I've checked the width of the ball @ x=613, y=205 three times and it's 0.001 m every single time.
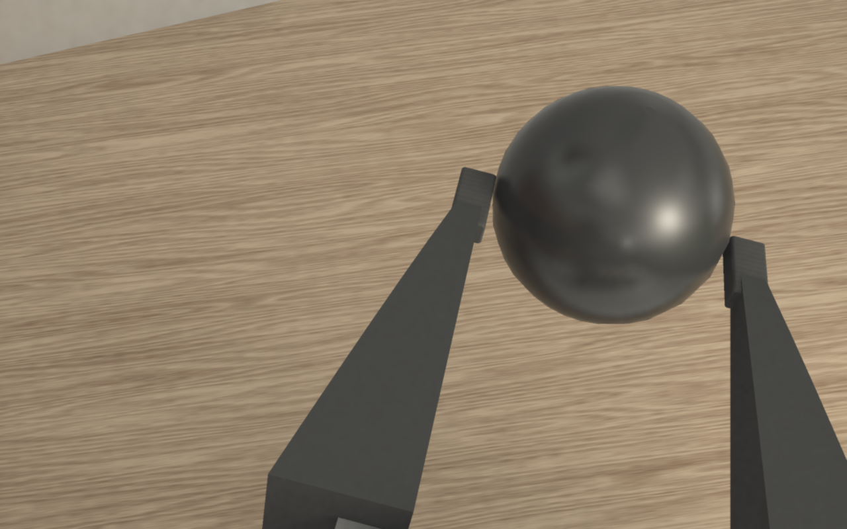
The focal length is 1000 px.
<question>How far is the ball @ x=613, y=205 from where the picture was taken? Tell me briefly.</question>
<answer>Depth: 0.25 m.</answer>
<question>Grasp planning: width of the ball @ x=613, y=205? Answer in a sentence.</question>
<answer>That 0.001 m doesn't fit this picture. I'd estimate 0.064 m.</answer>
